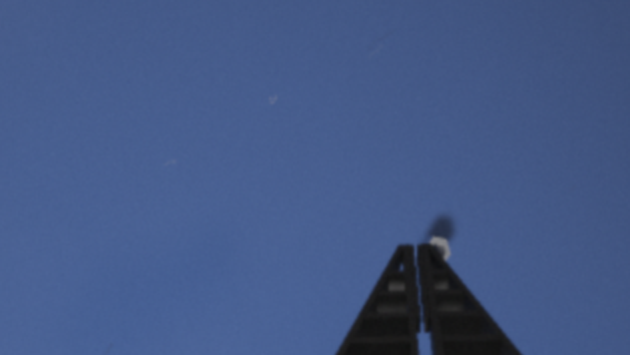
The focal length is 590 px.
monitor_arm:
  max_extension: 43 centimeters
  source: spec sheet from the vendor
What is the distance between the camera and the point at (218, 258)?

25.1 centimeters

